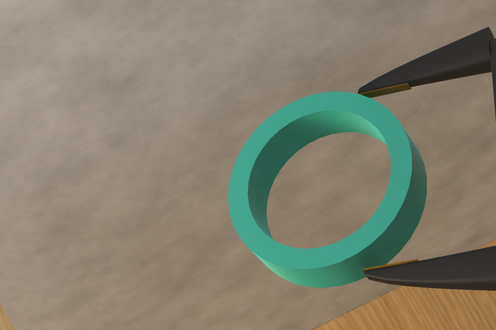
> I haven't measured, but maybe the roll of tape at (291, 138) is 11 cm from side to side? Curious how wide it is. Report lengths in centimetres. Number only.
9.6
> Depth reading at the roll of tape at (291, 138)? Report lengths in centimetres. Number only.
77.4
